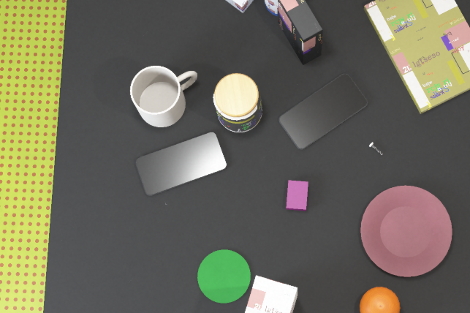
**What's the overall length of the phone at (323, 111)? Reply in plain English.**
Along its longest axis, the phone at (323, 111) measures 0.16 m.

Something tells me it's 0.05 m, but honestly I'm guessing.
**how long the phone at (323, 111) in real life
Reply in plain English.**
The overall length of the phone at (323, 111) works out to 0.16 m.

